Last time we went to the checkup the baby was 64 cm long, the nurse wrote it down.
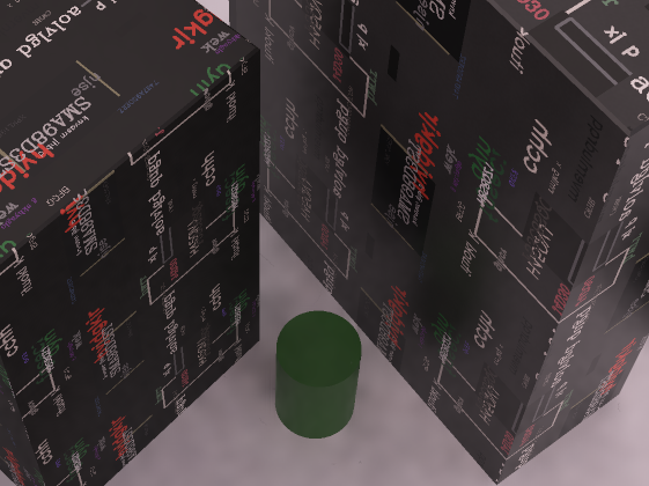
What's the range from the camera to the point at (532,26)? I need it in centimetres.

33.5

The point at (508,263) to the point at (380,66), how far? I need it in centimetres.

6.4

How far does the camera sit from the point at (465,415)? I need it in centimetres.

48.7

